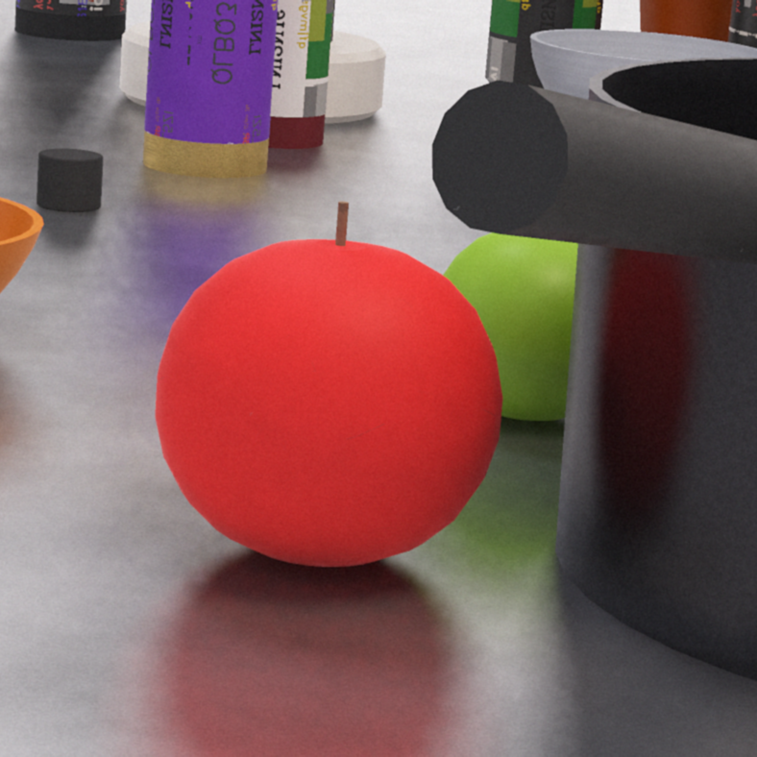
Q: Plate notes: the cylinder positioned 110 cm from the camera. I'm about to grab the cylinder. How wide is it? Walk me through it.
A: Depth ≈ 110.0 cm (from the question)
Edge pixels: (38, 179), (101, 181)
Span in pixels = √((101 - 38)² + (181 - 179)²) = 63 px
Focal length ≈ 2450 px
Physical span = depth × span in pixels / focal length = 110.0 × 63 / 2450 = 2.8 cm
